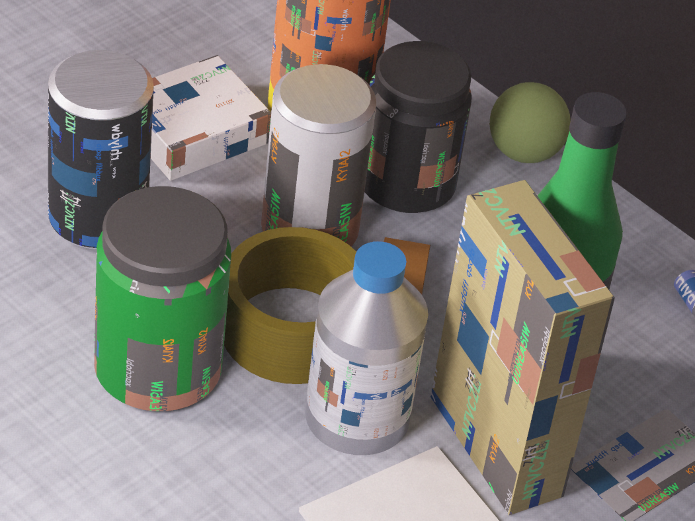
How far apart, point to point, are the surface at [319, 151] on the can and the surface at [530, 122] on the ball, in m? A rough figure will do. 0.2 m
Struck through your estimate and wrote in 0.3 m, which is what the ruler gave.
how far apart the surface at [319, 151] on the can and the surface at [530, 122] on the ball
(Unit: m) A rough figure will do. 0.3 m
